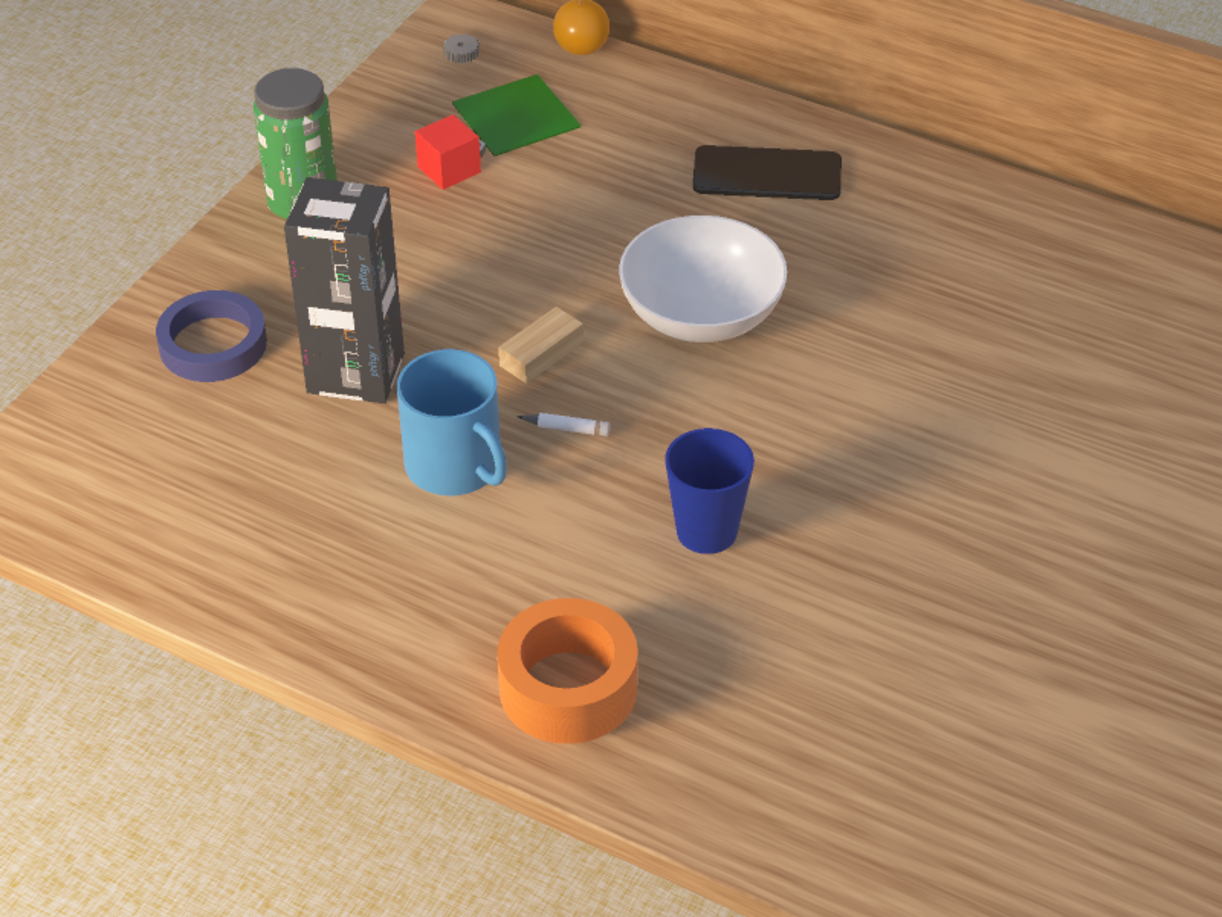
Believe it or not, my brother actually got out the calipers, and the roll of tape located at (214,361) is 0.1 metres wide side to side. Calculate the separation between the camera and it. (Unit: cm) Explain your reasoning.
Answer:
Real size = 10.0 cm, as given
Edges: (157, 345), (264, 327)
Size in the image = sqrt((264 - 157)^2 + (345 - 327)^2) = 109 px
Focal length ≈ 2350 px
Distance from the camera = focal length * real size / size in the image = 2350 * 10.0 / 109 = 215.6 cm
